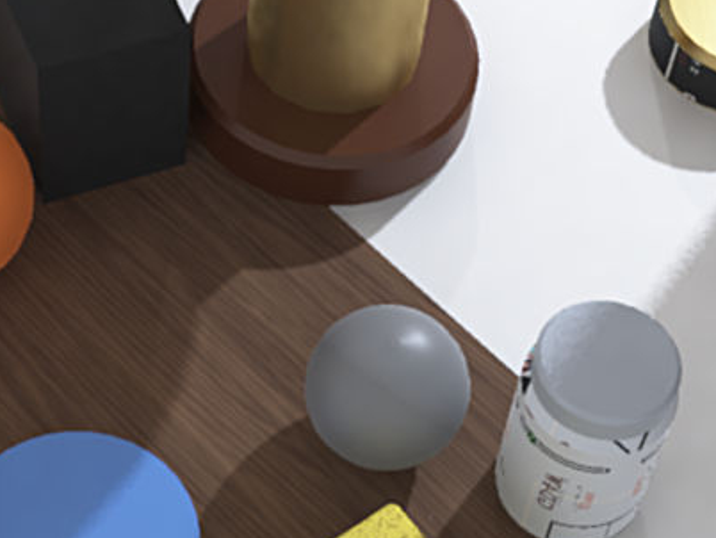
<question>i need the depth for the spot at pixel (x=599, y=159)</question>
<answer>The depth is 101.8 cm.</answer>
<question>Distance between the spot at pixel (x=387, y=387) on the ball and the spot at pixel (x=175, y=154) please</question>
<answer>Around 18 cm.</answer>
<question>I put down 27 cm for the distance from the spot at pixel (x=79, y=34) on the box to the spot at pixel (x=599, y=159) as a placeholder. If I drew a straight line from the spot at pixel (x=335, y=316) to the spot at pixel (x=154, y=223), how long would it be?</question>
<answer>It comes to 9.1 cm.</answer>
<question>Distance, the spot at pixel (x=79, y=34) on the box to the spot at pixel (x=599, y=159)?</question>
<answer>Around 25.2 cm.</answer>
